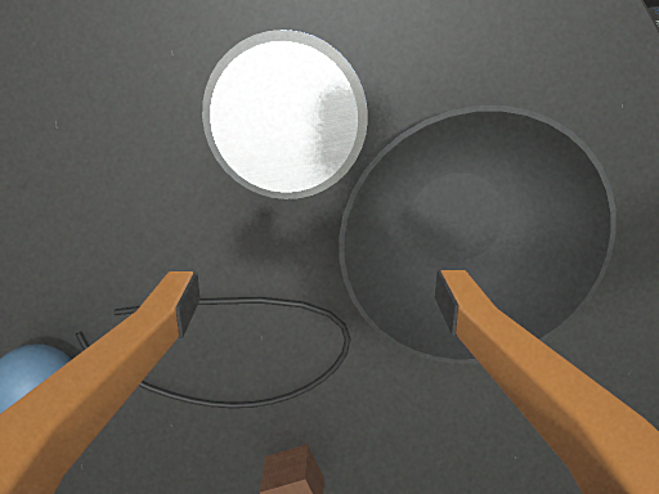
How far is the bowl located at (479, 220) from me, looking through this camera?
About 342 millimeters.
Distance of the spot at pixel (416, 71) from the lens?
About 313 millimeters.
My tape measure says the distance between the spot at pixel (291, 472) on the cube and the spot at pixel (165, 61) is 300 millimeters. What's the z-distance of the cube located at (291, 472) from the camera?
About 391 millimeters.
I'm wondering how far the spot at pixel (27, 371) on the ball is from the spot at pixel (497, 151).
About 331 millimeters.
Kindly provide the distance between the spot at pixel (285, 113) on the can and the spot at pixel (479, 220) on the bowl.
About 184 millimeters.
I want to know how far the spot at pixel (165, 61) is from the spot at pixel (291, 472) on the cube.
300 millimeters.
